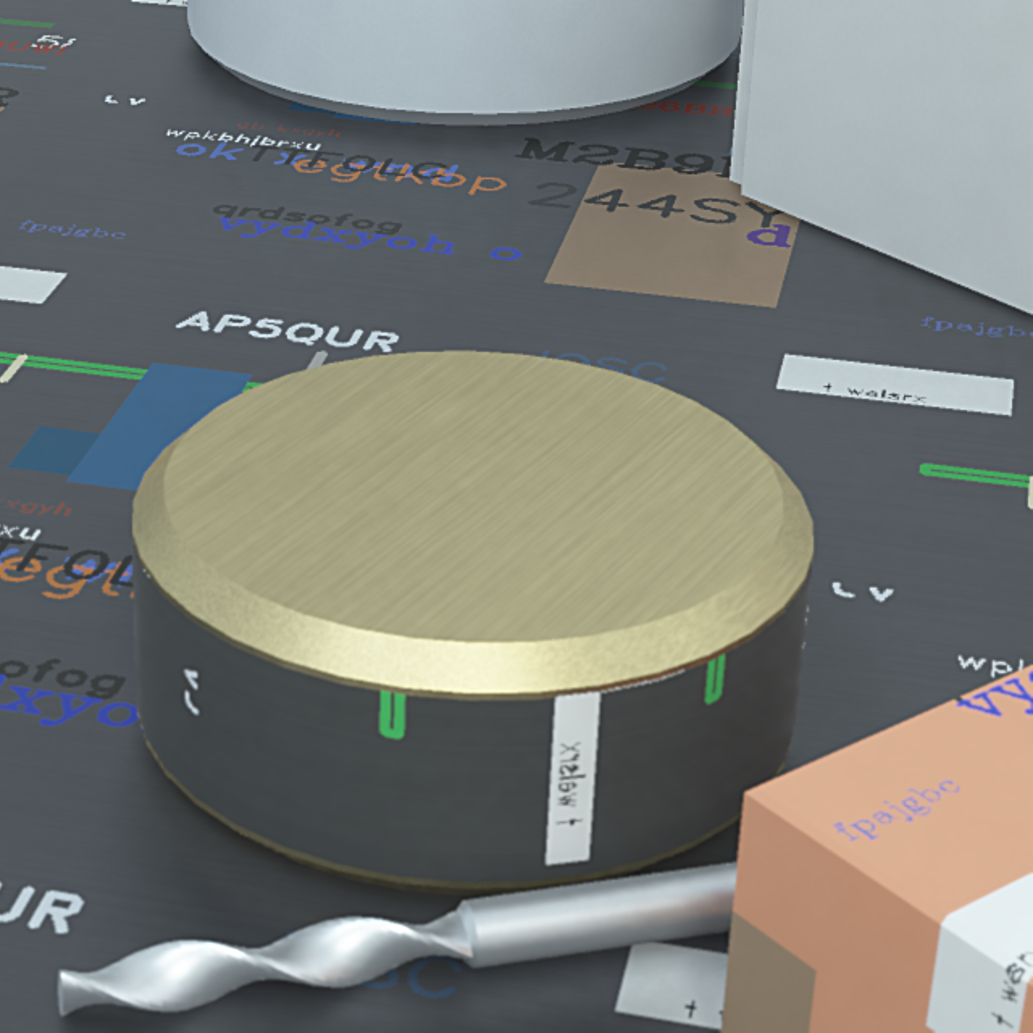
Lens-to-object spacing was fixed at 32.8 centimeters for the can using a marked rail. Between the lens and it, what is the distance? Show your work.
Distance from the camera ≈ 32.8 cm (given)
There's nothing to calculate: the depth is 32.8 cm.
